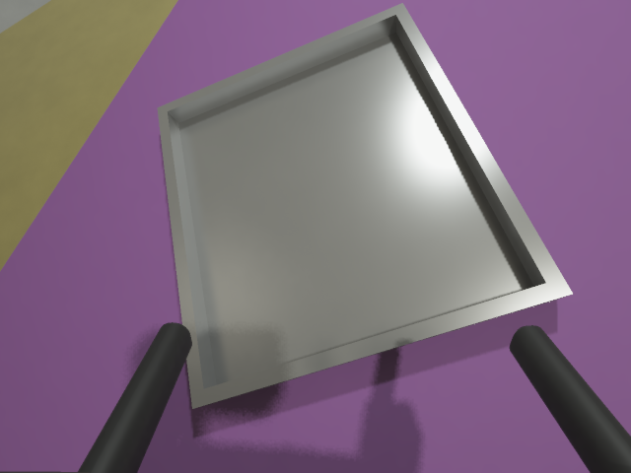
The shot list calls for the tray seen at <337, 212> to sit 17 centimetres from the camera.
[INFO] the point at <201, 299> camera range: 20 centimetres
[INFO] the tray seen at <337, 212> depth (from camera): 20 centimetres
